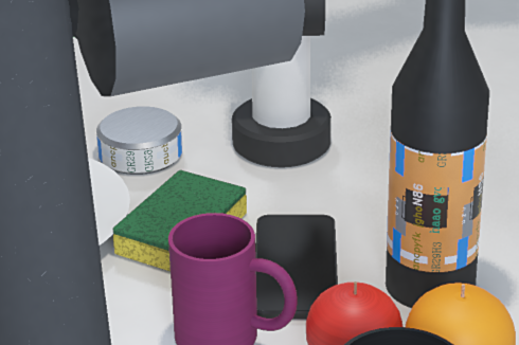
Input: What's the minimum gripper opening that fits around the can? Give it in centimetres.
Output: 8.2
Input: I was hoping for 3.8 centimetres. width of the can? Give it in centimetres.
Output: 8.2
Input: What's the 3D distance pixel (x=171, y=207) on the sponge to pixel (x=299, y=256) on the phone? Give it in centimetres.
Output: 12.5
